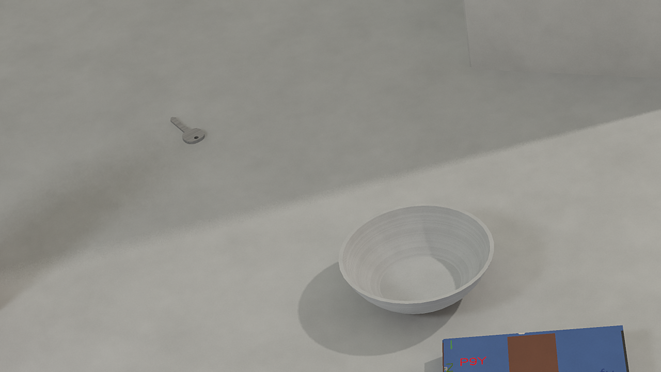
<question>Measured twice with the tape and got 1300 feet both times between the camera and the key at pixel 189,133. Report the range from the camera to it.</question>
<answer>I think there's been a mix-up: it looks like 5.1 feet, not 1300 feet.</answer>
